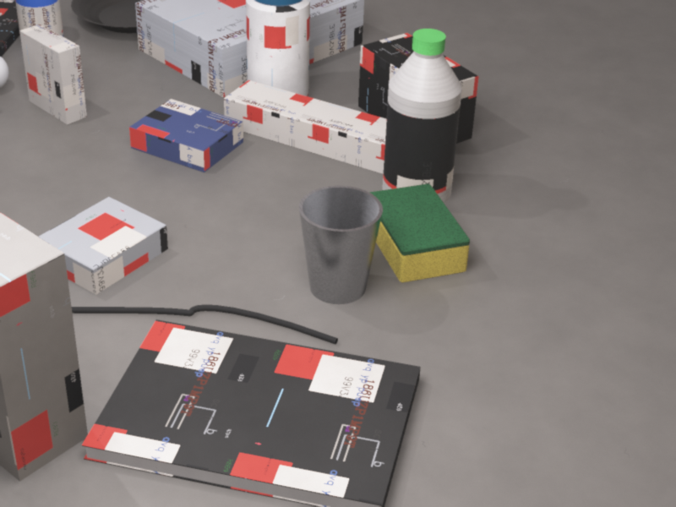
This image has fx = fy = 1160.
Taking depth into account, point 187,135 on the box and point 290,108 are 4.5 inches apart.
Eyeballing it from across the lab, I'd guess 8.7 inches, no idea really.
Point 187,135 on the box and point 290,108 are 4.5 inches apart.
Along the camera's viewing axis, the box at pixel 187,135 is 46.9 inches out.
